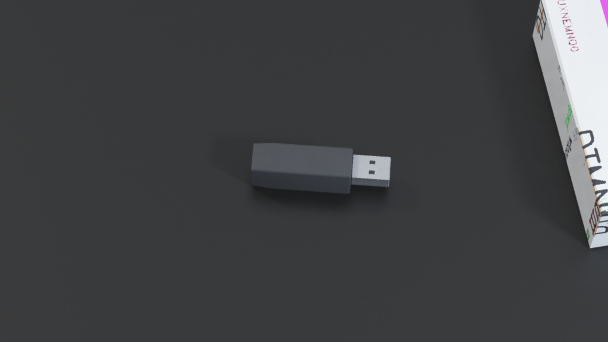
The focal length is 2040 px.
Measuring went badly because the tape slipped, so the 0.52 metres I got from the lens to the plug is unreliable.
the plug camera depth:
0.63 metres
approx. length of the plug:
0.04 metres
